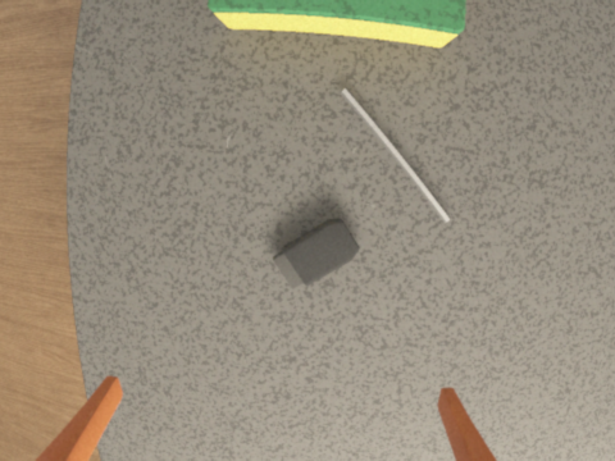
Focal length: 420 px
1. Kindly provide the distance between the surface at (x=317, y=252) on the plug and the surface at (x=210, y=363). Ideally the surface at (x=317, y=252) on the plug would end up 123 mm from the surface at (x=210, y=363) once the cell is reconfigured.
around 96 mm
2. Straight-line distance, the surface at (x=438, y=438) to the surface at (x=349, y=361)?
around 88 mm
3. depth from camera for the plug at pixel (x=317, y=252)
around 209 mm
